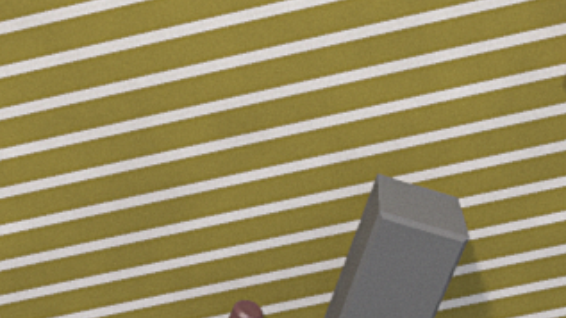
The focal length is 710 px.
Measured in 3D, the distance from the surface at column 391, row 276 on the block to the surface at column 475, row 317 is 0.048 meters.
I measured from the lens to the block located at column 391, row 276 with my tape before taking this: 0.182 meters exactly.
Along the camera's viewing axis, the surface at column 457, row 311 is 0.214 meters out.
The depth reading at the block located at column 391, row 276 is 0.182 meters.
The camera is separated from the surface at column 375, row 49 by 0.184 meters.
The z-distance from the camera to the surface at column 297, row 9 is 0.183 meters.
